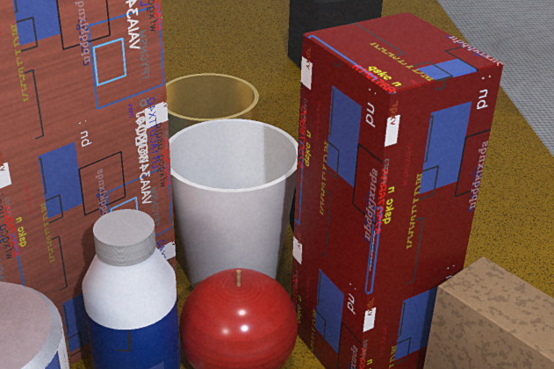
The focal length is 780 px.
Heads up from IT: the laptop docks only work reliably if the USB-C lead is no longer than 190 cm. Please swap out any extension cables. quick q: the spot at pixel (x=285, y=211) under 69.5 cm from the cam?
yes

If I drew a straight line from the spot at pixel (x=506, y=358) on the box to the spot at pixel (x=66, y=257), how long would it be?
23.7 cm

